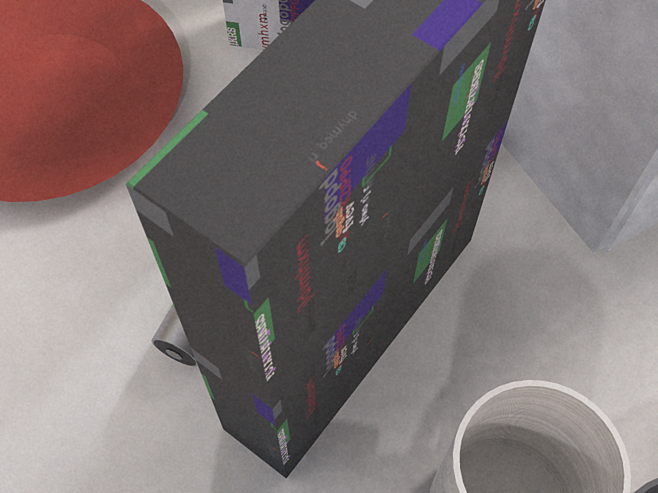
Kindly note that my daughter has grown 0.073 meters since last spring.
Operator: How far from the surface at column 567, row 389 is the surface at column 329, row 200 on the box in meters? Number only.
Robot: 0.191
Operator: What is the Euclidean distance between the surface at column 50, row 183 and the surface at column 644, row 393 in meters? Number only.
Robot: 0.418
